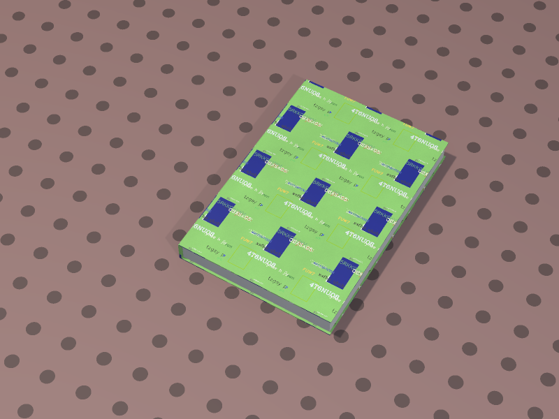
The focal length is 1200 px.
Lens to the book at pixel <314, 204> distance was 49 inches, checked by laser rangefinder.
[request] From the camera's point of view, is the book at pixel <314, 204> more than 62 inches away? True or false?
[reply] False
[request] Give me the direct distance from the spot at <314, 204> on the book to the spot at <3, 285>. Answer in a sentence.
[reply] I get 13 inches.
